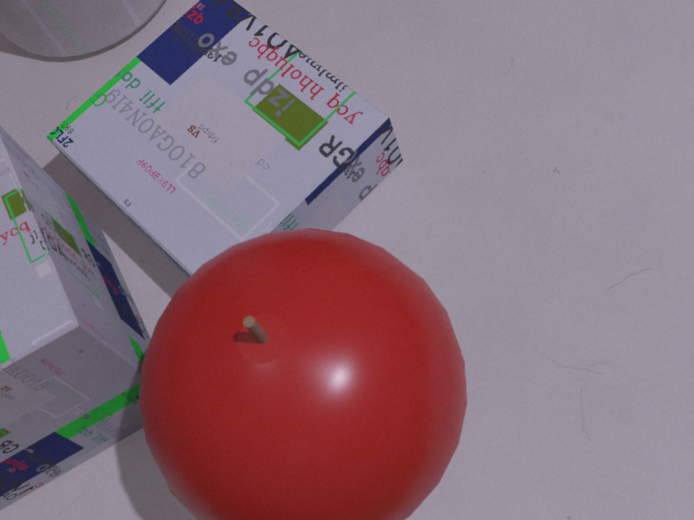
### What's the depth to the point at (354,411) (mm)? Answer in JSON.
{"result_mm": 209}

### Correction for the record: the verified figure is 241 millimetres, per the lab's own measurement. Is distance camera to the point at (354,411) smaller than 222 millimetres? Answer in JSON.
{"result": false}

